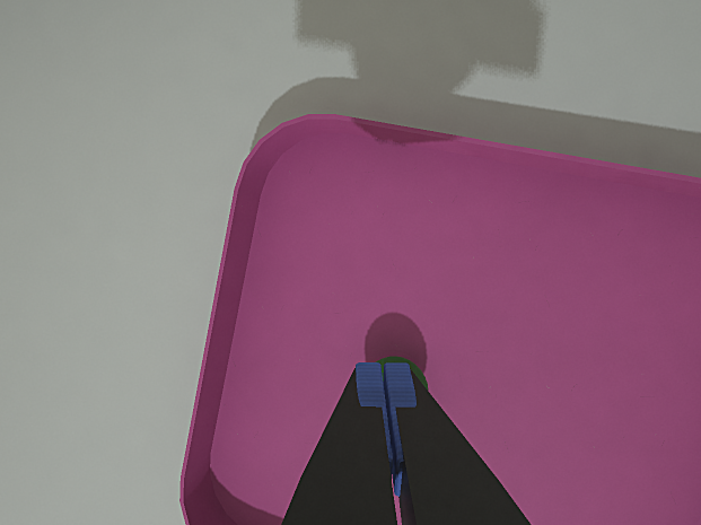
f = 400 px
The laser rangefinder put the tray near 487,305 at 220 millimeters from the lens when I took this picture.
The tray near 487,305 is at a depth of 220 millimeters.
